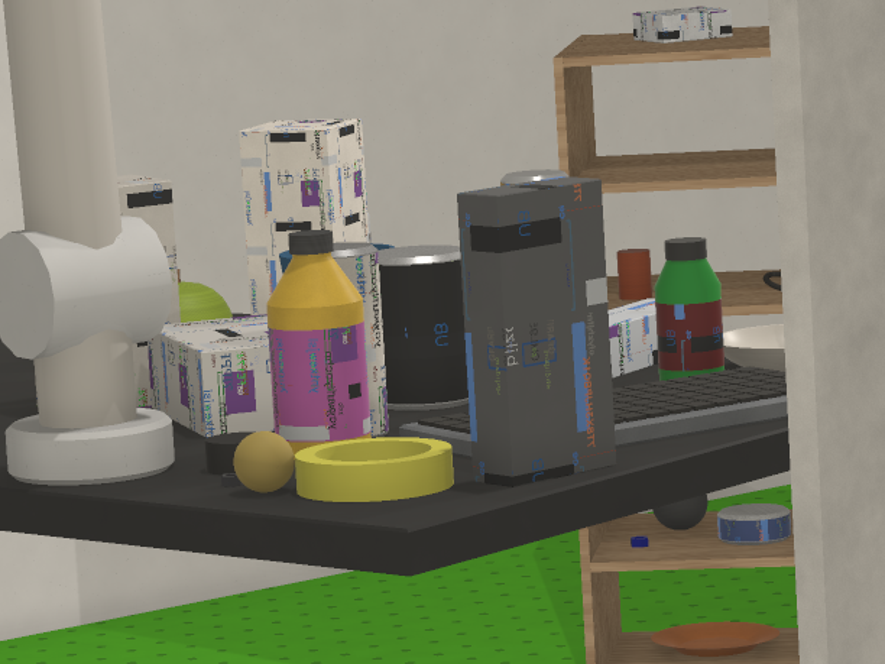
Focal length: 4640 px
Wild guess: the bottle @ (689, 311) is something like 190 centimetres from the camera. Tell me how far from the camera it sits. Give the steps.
Physical size ≈ 9.8 cm
Endpoints: (685, 237), (692, 374)
Apparent size = √((692 − 685)² + (374 − 237)²) = 137 px
Depth = focal length × physical size ÷ apparent size = 4640 × 9.8 ÷ 137 = 331.9 cm
